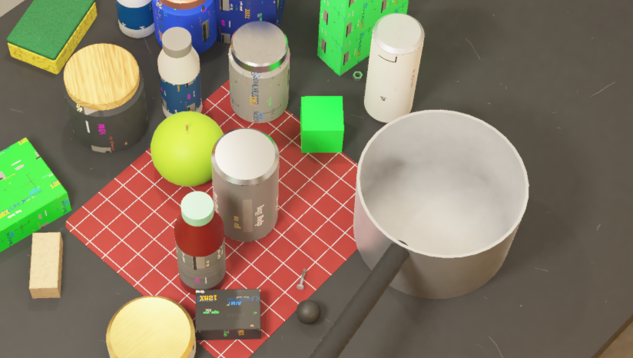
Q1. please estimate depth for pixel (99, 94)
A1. 1.33 metres.

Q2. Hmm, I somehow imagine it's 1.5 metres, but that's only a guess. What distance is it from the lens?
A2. 1.33 metres.

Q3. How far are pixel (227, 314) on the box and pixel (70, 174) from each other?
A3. 0.25 metres.

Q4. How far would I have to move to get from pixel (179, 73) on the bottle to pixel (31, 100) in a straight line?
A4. 0.19 metres.

